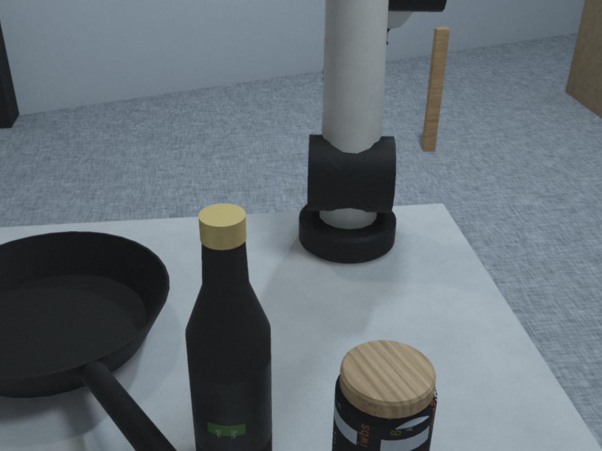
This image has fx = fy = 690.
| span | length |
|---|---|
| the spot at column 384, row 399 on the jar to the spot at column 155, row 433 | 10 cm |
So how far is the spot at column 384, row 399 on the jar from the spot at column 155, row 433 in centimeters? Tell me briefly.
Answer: 10 cm
